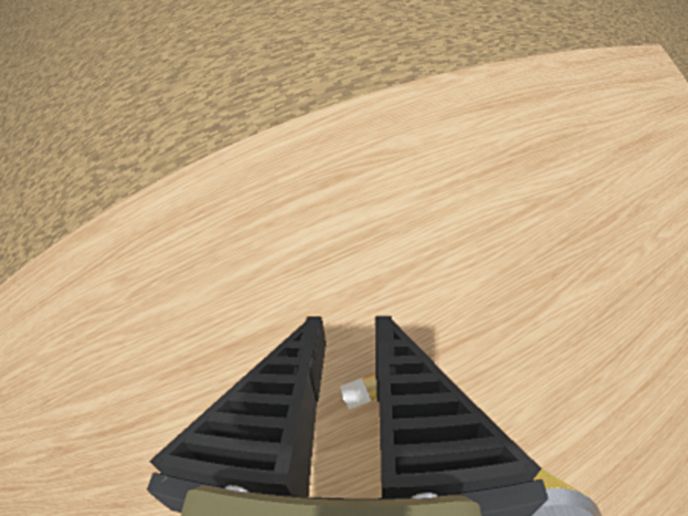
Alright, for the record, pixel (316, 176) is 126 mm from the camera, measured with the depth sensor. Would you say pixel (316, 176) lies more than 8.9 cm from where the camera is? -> Yes.
